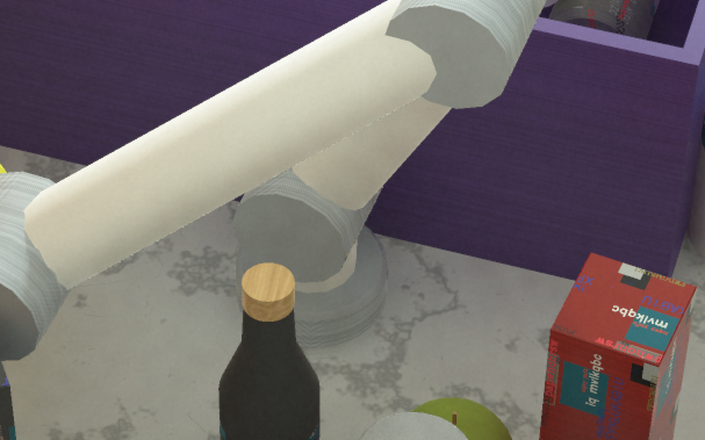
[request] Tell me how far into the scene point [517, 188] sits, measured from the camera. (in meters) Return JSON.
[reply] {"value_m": 1.78}
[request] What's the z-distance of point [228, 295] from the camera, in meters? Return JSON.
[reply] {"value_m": 1.81}
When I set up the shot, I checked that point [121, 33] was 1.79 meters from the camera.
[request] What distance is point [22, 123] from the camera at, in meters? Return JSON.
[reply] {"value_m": 1.88}
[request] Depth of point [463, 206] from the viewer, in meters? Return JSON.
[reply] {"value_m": 1.81}
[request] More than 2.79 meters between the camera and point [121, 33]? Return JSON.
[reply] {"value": false}
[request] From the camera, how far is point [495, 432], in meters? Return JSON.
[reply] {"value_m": 1.64}
